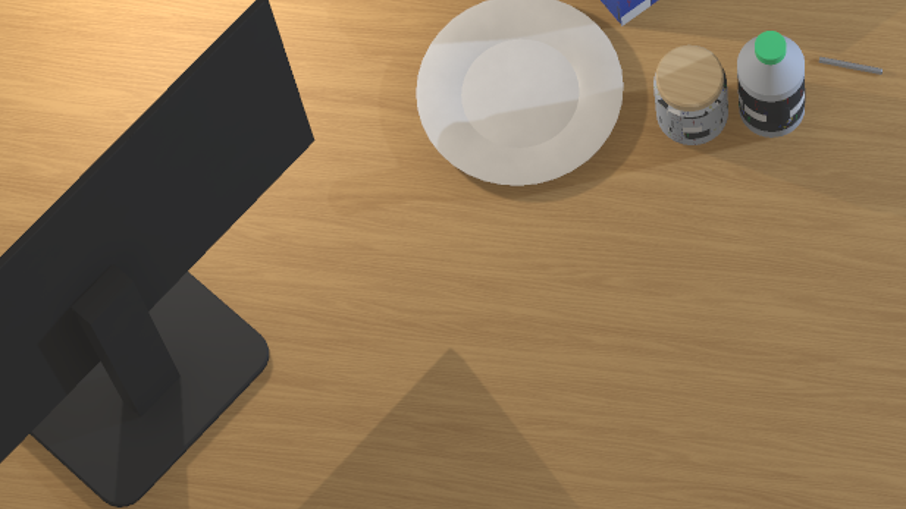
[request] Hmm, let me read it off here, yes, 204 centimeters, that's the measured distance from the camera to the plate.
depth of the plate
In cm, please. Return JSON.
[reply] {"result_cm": 204}
